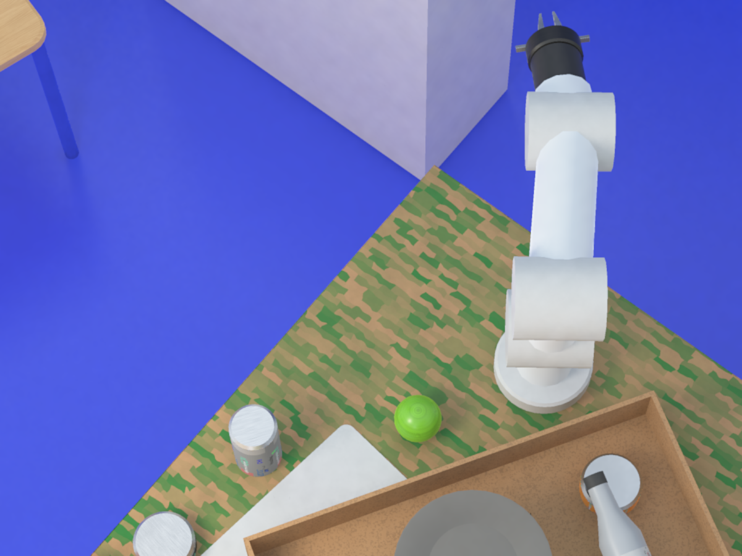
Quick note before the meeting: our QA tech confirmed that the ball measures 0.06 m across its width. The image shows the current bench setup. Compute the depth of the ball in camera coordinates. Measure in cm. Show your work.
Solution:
Real size ≈ 6.0 cm (from the question)
Edge pixels: (394, 418), (441, 418)
Apparent size = 441 - 394 = 47 px
Focal length ≈ 2040 px
Distance = focal length × real size / apparent size = 2040 × 6.0 / 47 = 260.4 cm
